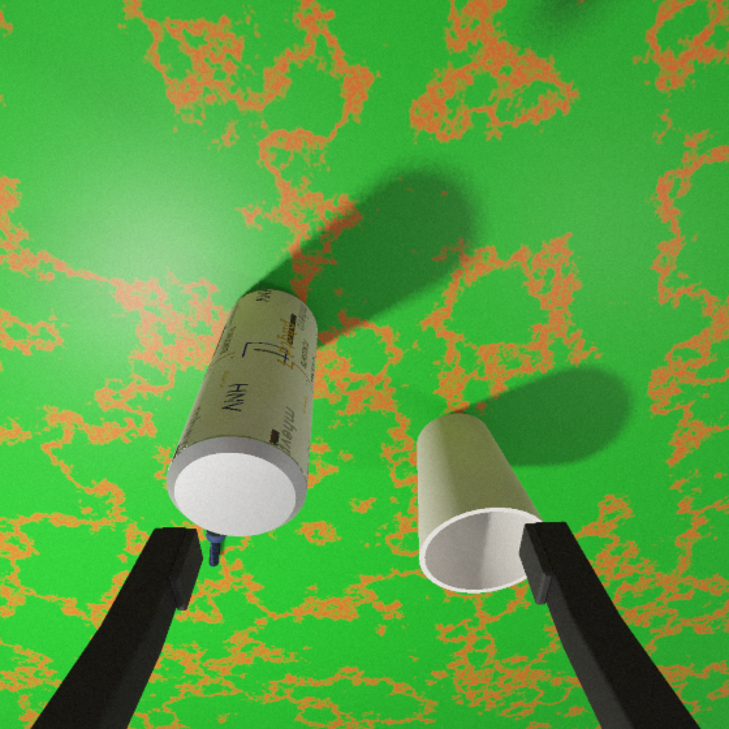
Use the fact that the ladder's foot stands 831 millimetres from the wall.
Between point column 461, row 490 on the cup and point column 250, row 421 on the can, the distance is 140 millimetres.
